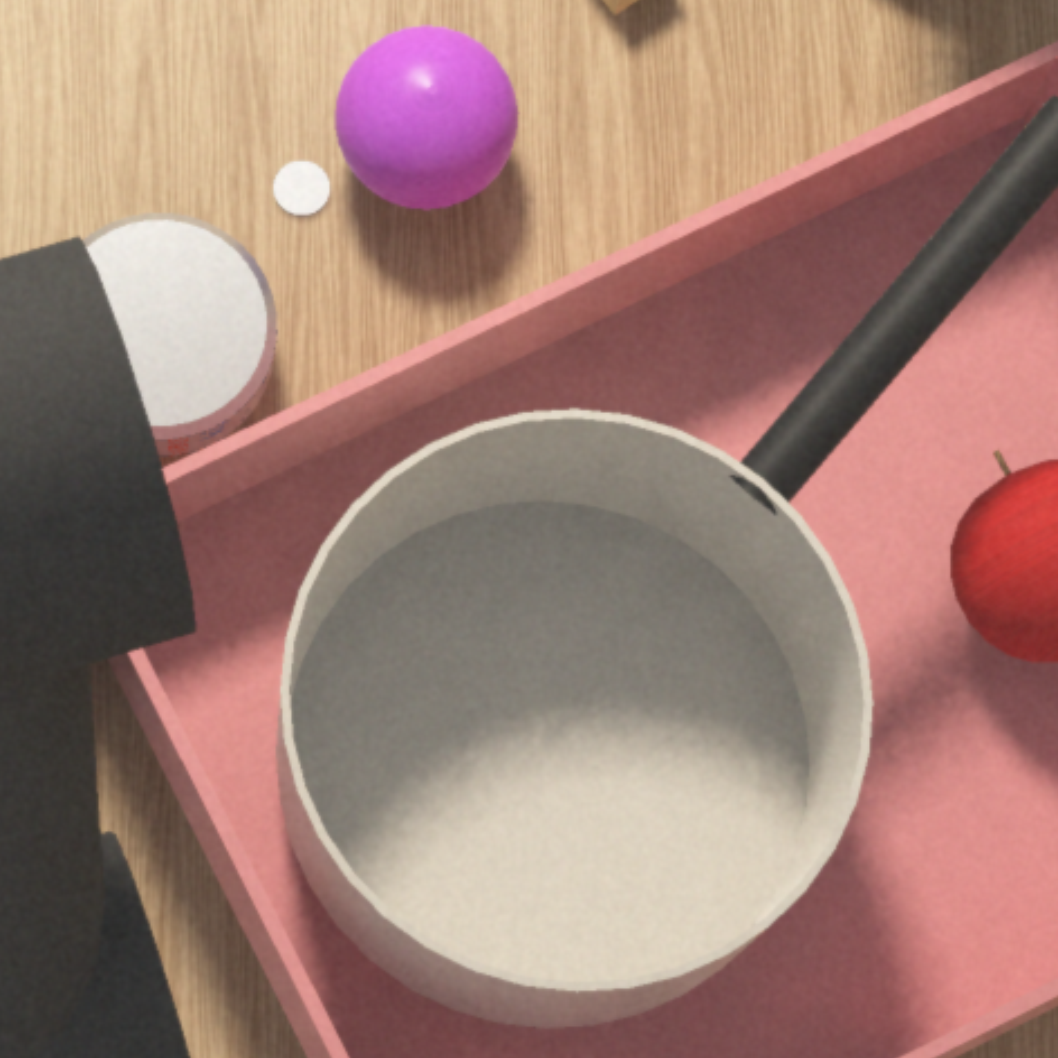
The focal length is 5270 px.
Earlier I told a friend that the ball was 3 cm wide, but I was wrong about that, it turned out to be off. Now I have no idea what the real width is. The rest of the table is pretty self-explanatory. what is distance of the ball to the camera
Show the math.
Physical size ≈ 6.5 cm
Opposite edges: (363, 181), (489, 54)
Size in the image = √((489 - 363)² + (181 - 54)²) = 179 px
Distance from the camera = focal length · physical size / size in the image = 5270 · 6.5 / 179 = 191.4 cm
